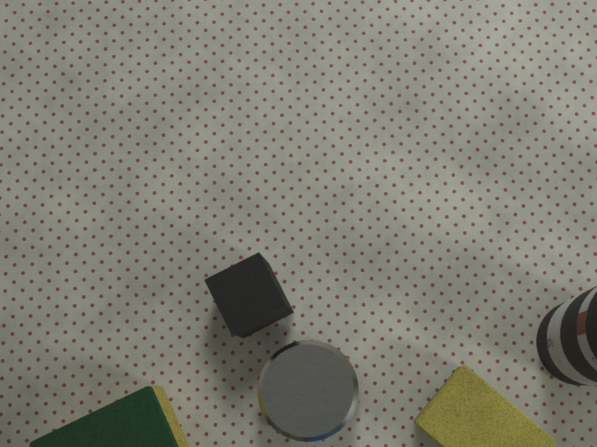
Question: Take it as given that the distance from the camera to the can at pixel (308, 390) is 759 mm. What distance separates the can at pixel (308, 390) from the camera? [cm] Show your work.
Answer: Depth ≈ 75.9 cm (from the question)
So the depth is 75.9 cm.
